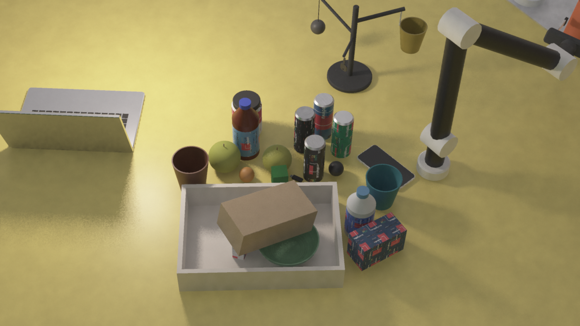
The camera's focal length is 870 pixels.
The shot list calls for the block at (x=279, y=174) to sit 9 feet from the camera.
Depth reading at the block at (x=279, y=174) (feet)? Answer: 7.1
